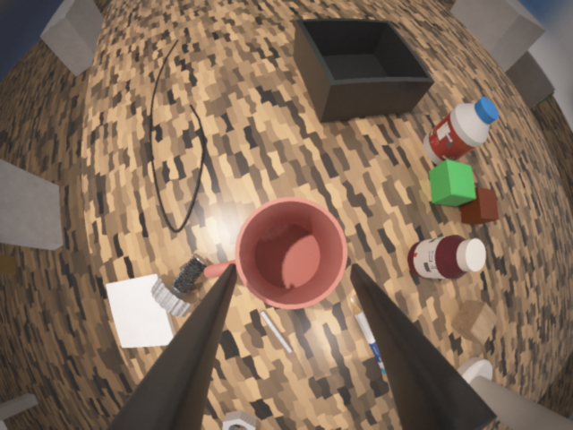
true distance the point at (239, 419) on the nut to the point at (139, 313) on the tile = 17.2 cm
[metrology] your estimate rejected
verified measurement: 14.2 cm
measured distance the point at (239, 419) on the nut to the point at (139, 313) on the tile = 14.2 cm
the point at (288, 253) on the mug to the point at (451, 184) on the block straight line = 17.3 cm
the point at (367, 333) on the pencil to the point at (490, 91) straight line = 45.1 cm
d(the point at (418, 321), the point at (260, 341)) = 16 cm
